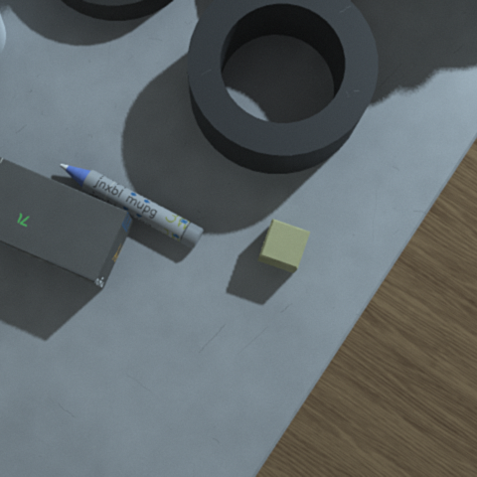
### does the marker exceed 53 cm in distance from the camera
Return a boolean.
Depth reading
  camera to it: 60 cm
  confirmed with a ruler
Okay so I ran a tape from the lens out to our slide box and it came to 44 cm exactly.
true

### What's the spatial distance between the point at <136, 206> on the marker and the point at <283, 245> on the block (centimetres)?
11 cm

